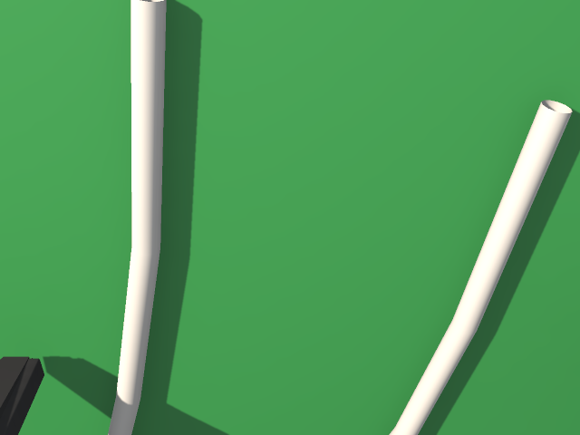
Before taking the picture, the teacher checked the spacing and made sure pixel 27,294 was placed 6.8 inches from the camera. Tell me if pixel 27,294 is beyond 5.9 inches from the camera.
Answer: yes
